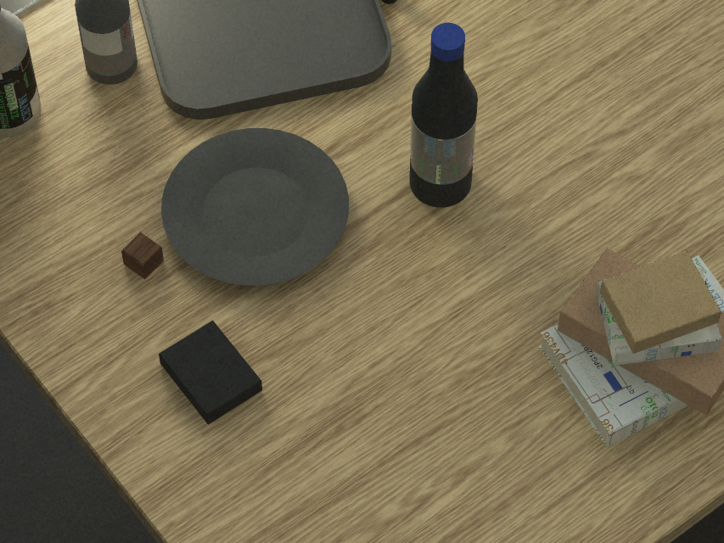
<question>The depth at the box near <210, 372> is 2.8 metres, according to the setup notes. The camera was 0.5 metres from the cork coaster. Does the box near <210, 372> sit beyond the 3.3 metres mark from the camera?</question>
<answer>no</answer>
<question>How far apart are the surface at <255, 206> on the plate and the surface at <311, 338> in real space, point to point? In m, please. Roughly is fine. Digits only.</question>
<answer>0.2</answer>
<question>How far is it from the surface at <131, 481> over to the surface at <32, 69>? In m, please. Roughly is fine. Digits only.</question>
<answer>0.6</answer>
